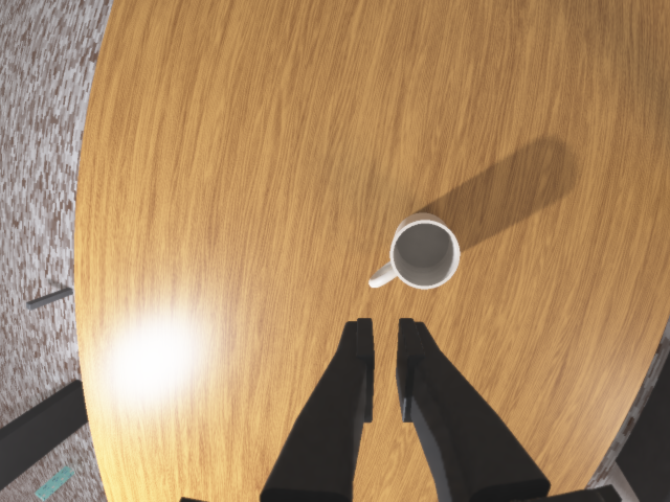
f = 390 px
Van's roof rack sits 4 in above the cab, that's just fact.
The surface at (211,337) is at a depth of 21 in.
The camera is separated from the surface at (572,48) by 14 in.
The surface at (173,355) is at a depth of 22 in.
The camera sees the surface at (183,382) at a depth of 22 in.
